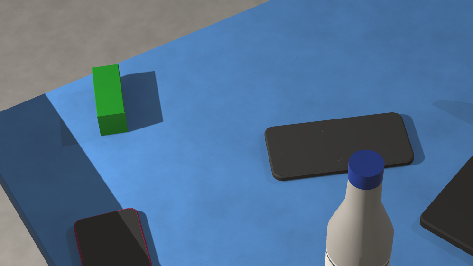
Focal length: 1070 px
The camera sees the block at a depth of 1212mm.
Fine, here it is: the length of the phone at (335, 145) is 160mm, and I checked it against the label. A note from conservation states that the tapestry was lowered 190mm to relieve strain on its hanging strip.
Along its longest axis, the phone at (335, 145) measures 160mm.
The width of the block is 31mm.
